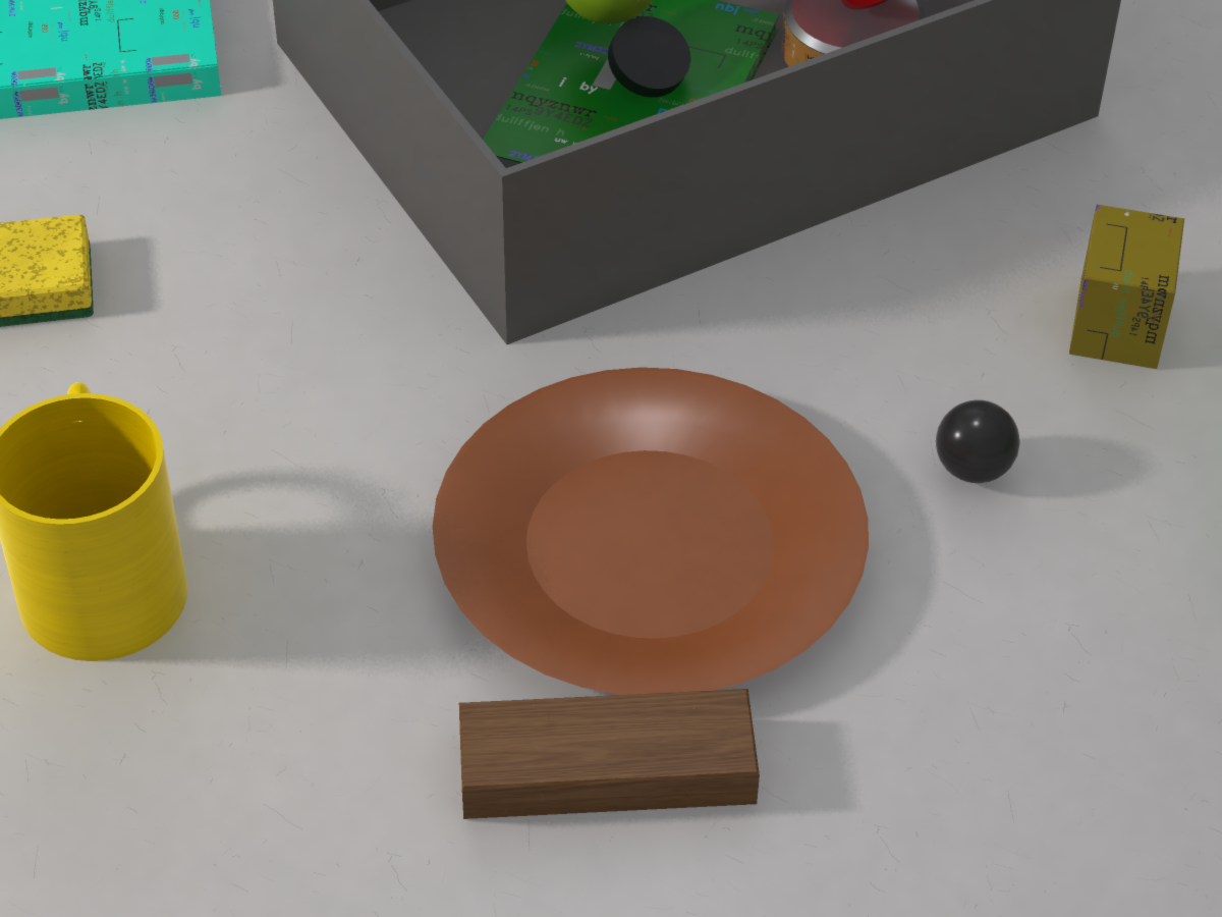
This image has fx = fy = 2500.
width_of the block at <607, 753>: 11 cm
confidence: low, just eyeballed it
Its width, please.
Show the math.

Distance from the camera ≈ 115.4 cm
Edge pixels: (606, 696), (612, 810)
Size in the image = √((612 − 606)² + (810 − 696)²) = 114 px
Real size = distance from the camera × size in the image ÷ focal length = 115.4 × 114 ÷ 2500 = 5.3 cm
